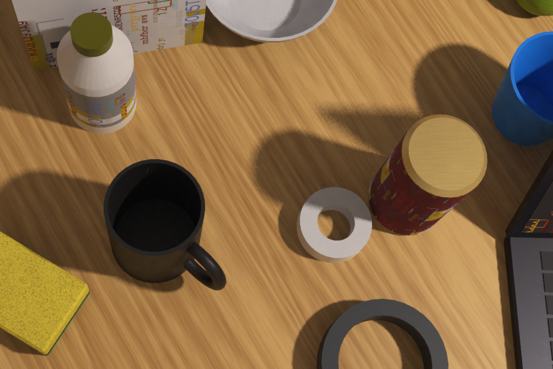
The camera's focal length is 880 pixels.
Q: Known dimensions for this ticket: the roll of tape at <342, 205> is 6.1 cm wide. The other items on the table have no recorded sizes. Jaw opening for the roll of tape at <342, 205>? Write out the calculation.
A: True span ≈ 6.1 cm (given)
So the width is 6.1 cm.
